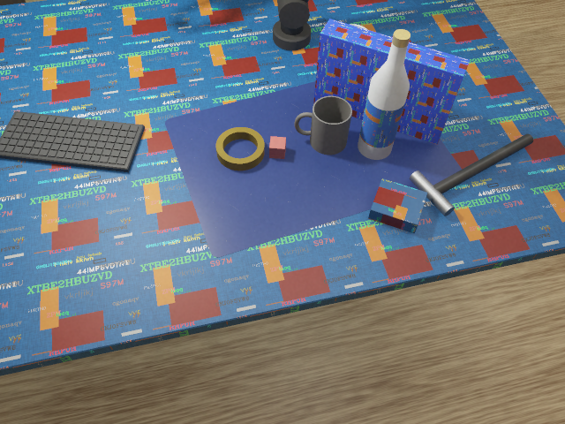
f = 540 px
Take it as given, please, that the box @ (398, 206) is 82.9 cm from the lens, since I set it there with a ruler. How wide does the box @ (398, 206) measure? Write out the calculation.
Depth = 82.9 cm (as stated)
Edges: (374, 198), (421, 213)
Apparent span = √((421 − 374)² + (213 − 198)²) = 49 px
Real span = depth × apparent span / focal length = 82.9 × 49 / 540 = 7.5 cm
